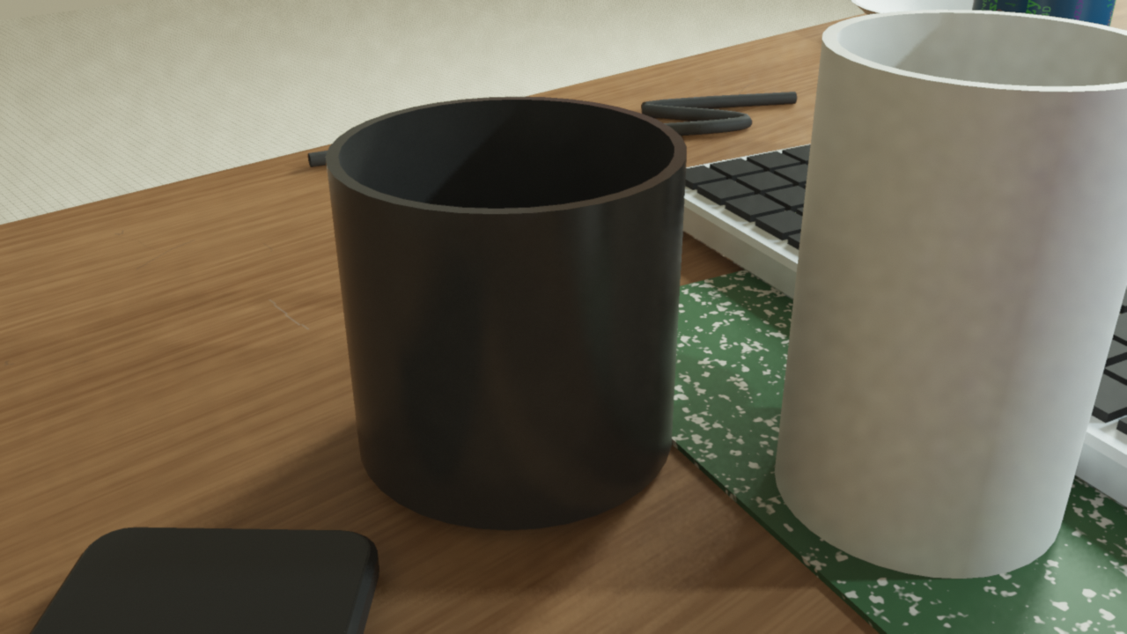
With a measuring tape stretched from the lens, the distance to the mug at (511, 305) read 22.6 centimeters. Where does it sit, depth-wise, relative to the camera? 22.6 centimeters
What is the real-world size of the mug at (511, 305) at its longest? 11.9 centimeters
